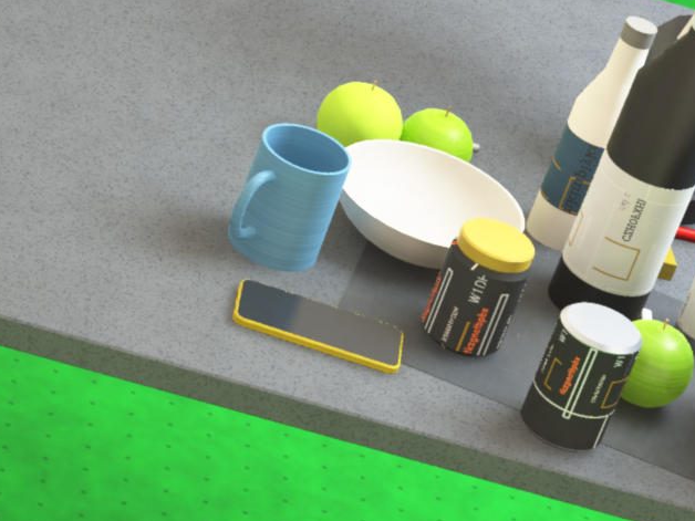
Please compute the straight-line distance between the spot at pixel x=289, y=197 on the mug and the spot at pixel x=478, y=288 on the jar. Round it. 0.2 m
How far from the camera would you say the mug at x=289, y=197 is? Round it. 3.5 m
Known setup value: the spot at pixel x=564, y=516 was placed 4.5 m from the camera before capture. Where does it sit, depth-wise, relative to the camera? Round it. 4.5 m
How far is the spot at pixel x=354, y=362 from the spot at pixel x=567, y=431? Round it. 0.2 m
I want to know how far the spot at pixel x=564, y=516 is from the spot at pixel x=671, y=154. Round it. 1.3 m
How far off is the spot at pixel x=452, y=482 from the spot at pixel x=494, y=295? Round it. 1.3 m
